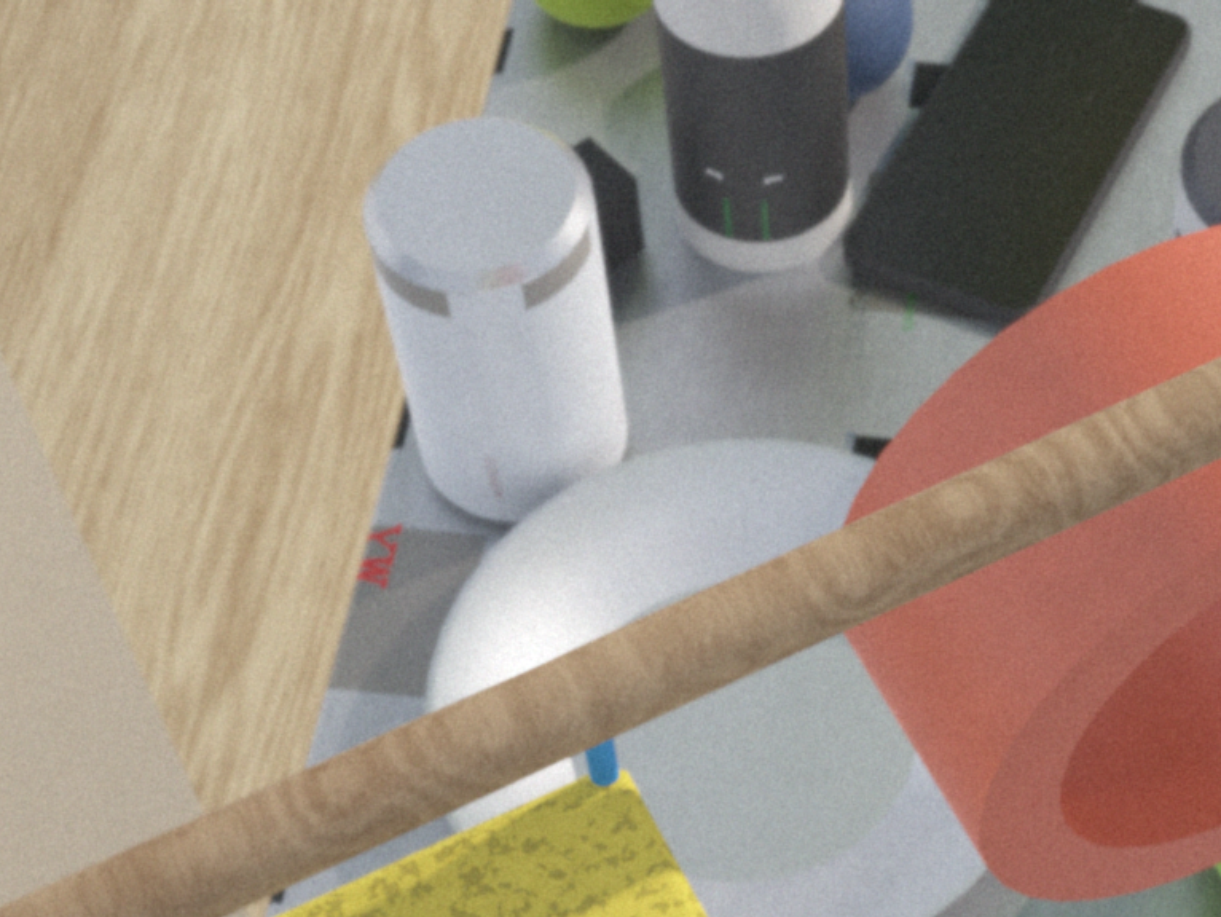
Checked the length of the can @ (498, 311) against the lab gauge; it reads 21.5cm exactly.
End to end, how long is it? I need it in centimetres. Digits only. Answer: 21.5
